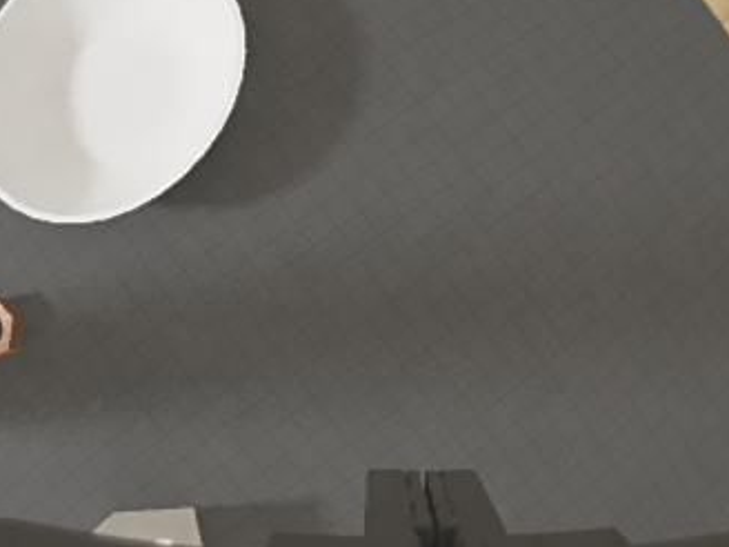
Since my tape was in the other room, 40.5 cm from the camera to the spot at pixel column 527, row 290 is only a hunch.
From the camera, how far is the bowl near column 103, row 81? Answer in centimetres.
24.9 cm
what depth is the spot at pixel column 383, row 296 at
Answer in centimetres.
25.4 cm
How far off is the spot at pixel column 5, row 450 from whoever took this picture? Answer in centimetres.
23.8 cm
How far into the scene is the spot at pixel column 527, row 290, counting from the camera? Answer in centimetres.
25.8 cm
